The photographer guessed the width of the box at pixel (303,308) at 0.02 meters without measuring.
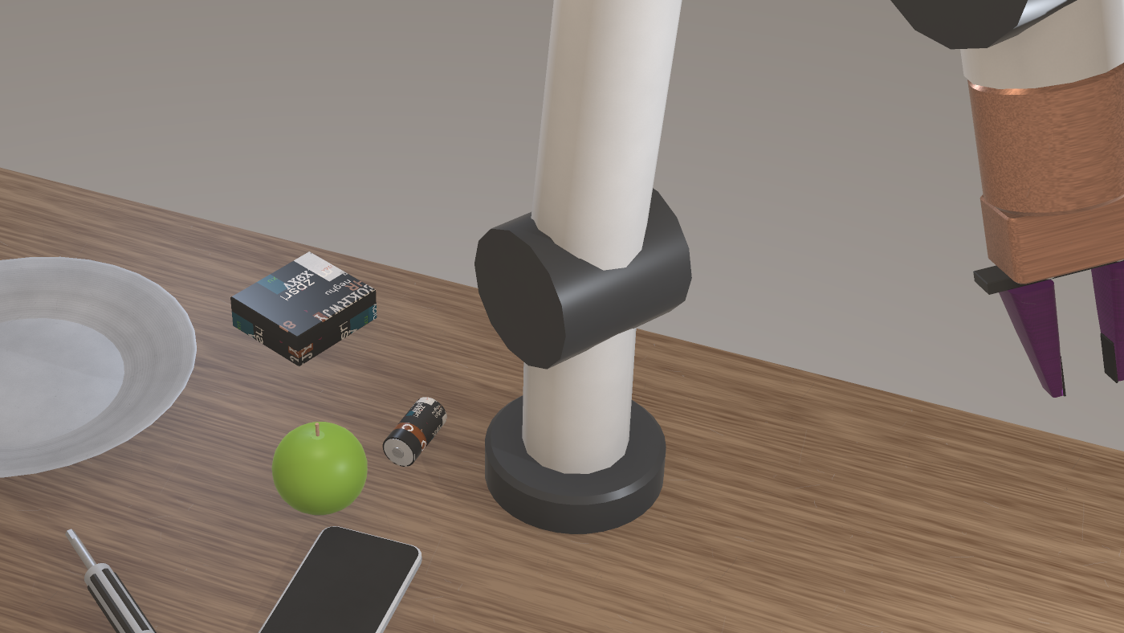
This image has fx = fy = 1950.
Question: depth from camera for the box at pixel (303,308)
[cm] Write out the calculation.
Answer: Physical size ≈ 9.1 cm
Edge pixels: (253, 338), (353, 276)
Size in pixels = √((353 - 253)² + (338 - 276)²) = 118 px
Distance = focal length · physical size / size in pixels = 1950 · 9.1 / 118 = 150.4 cm
